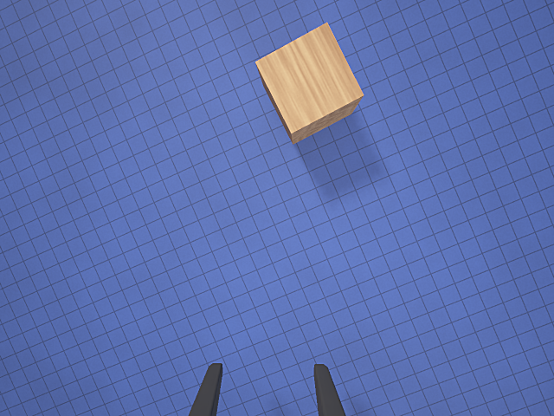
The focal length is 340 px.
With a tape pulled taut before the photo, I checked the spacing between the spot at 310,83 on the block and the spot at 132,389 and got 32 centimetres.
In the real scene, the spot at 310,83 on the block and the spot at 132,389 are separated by 32 centimetres, point to point.
